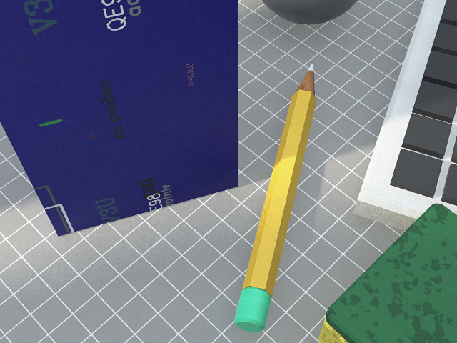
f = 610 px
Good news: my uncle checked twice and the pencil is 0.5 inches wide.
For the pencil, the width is 0.5 inches.
